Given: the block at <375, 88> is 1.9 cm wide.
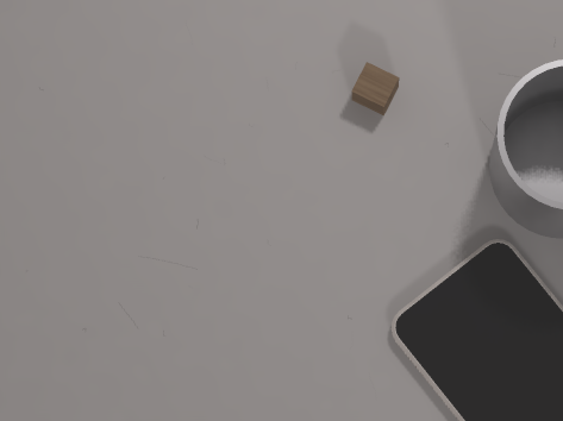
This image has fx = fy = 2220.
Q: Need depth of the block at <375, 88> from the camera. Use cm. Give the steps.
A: Actual size: about 1.9 cm, as given
Edge pixels: (357, 79), (392, 97)
Size in the image = sqrt((392 - 357)^2 + (97 - 79)^2) = 39 px
Distance = focal length * actual size / size in the image = 2220 * 1.9 / 39 = 108.2 cm
